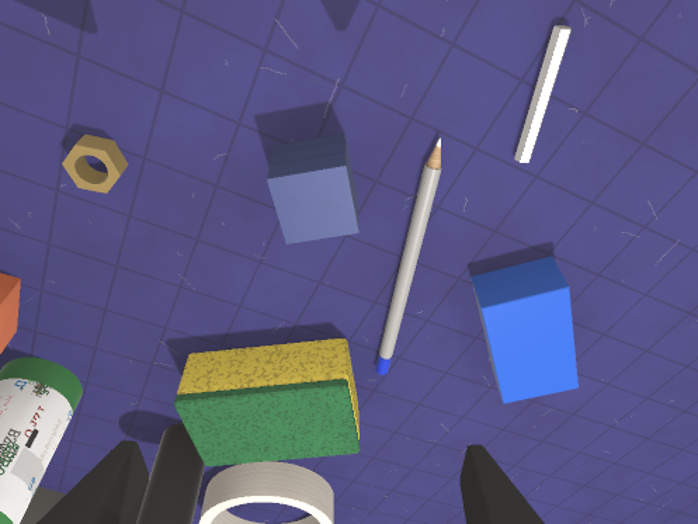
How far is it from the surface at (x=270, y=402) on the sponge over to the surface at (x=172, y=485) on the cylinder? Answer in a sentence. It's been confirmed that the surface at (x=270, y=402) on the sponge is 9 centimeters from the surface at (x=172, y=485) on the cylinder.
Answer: You said it's 9 centimeters.
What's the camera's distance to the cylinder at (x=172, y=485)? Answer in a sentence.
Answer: The camera is 30 centimeters from the cylinder at (x=172, y=485).
